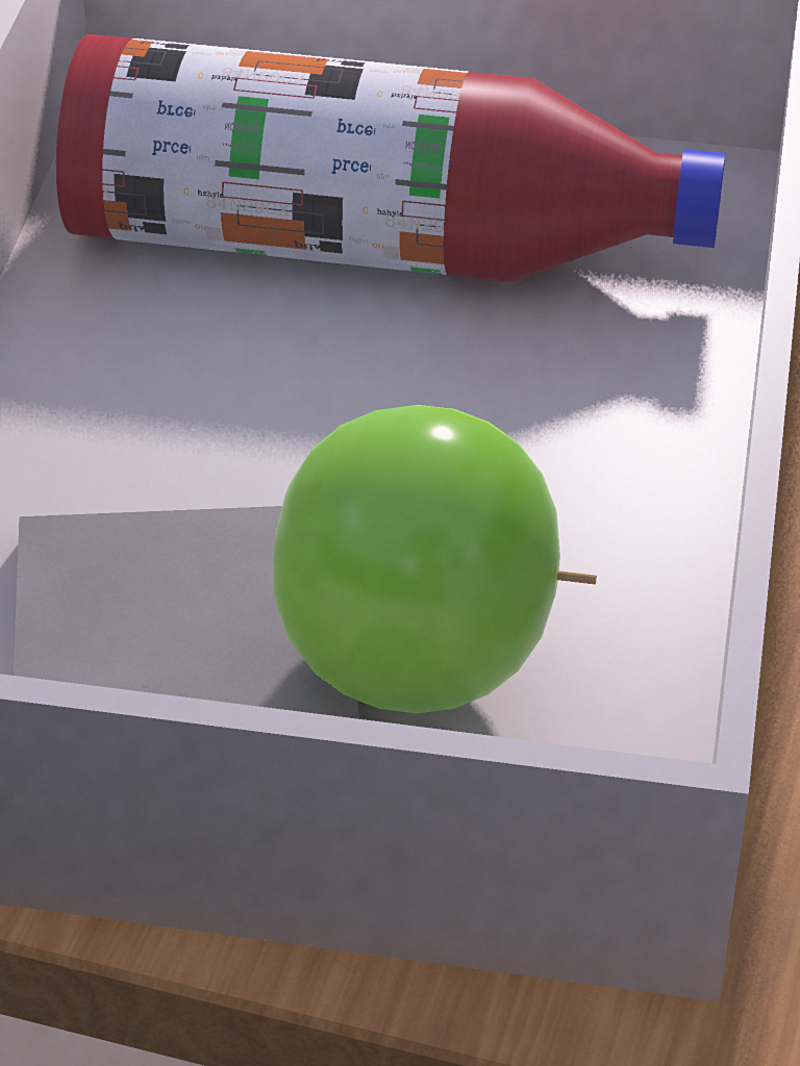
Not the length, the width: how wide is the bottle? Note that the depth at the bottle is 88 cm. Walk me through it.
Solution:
Distance = 88.0 cm, as given
Endpoints: (378, 266), (399, 64)
Size in the image = √((399 − 378)² + (266 − 64)²) = 203 px
Focal length ≈ 2790 px
Physical size = distance × size in the image ÷ focal length = 88.0 × 203 ÷ 2790 = 6.4 cm
